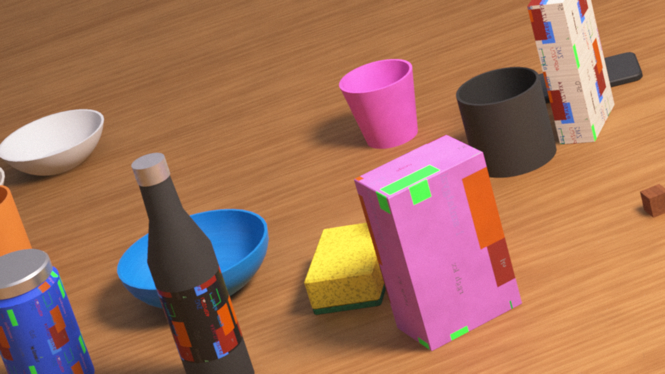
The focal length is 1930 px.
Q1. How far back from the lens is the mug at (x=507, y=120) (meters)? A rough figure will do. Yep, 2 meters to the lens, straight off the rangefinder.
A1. Depth: 2 meters.

